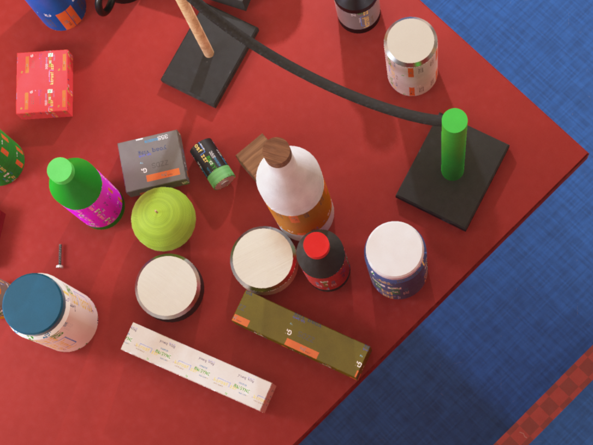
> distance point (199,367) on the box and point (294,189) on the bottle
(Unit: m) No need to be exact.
0.3 m.
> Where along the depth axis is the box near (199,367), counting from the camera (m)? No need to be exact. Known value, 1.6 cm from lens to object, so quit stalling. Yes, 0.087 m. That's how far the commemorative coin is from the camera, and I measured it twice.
I think there's been a mix-up: it looks like 1.6 m, not 1.6 cm.
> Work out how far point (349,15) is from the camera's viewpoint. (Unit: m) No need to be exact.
1.6 m.
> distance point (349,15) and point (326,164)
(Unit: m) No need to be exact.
0.2 m.
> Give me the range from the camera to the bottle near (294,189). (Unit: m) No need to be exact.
1.4 m.
